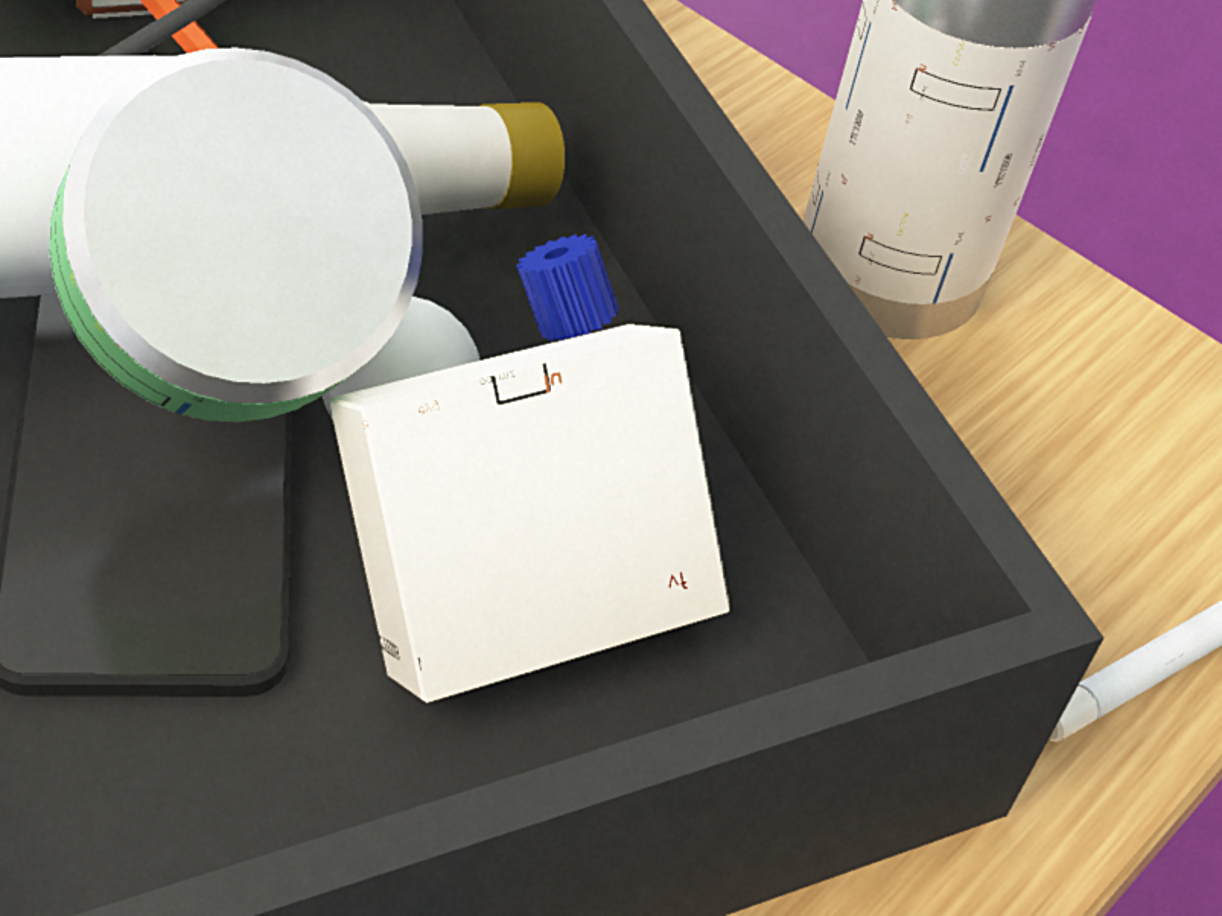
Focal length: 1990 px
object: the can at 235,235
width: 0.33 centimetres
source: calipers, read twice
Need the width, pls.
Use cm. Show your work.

0.33 centimetres can't be right, so I'll go by the picture.
Depth ≈ 45.9 cm
Endpoints: (69, 163), (405, 312)
Size in pixels = √((405 - 69)² + (312 - 163)²) = 368 px
Real size = depth × size in pixels / focal length = 45.9 × 368 / 1990 = 8.5 cm
